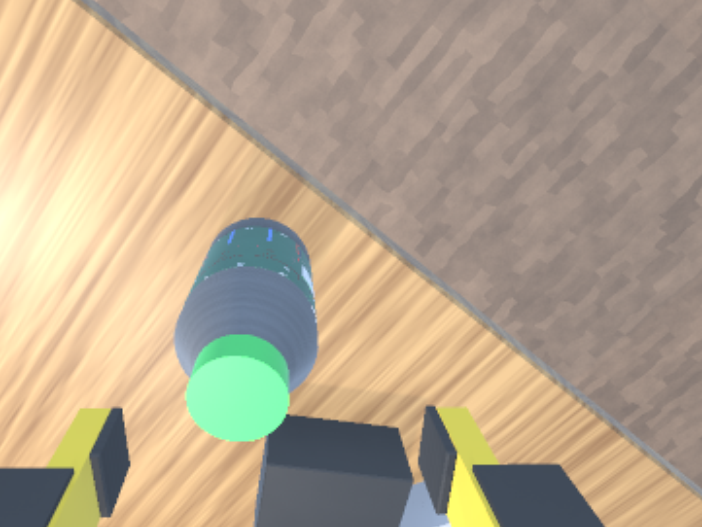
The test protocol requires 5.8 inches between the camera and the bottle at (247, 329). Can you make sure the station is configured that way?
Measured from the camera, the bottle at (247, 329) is 6 inches away.
